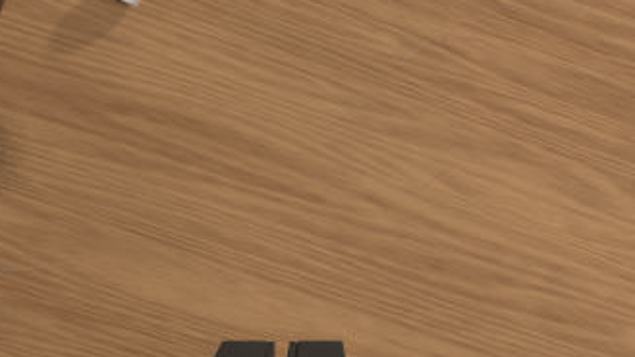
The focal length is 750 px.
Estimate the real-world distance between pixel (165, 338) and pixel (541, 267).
161 mm
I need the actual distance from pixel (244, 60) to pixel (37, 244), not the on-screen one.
112 mm
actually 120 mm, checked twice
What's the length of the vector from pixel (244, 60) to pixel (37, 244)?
120 mm
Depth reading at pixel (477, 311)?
346 mm
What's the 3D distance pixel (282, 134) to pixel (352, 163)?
34 mm
